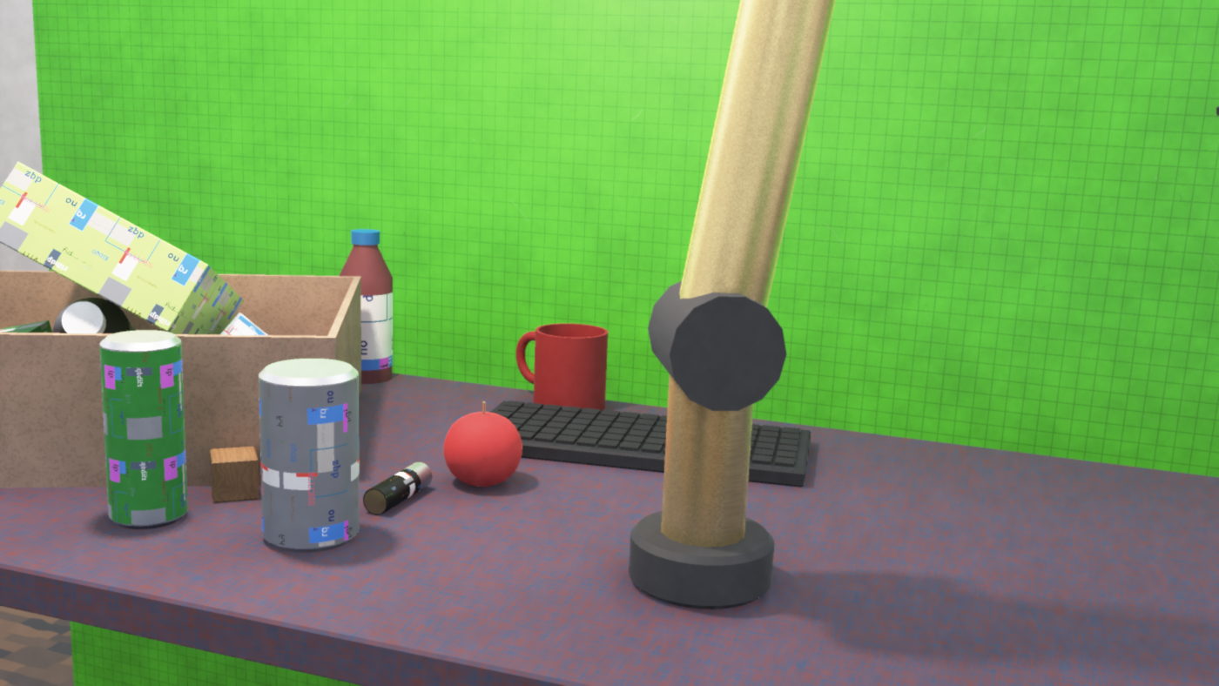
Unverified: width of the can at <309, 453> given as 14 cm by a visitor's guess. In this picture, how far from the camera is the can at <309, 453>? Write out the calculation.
Physical size ≈ 6.4 cm
Endpoints: (260, 455), (357, 454)
Size in the image = √((357 - 260)² + (455 - 454)²) = 97 px
Focal length ≈ 1160 px
Distance from the camera = focal length · physical size / size in the image = 1160 · 6.4 / 97 = 76.5 cm
